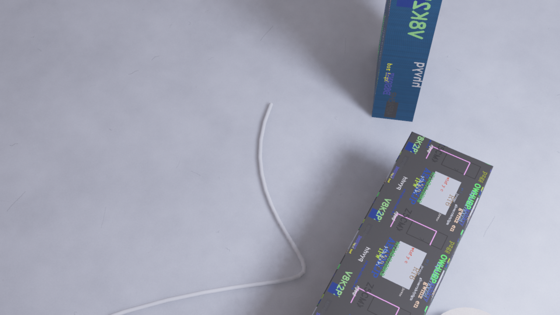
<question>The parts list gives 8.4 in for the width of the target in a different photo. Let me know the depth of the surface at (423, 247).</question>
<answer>about 22.1 in</answer>
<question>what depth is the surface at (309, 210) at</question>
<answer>about 25.8 in</answer>
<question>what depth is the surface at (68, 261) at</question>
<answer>about 24.9 in</answer>
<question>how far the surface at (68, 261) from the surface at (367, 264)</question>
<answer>about 9.3 in</answer>
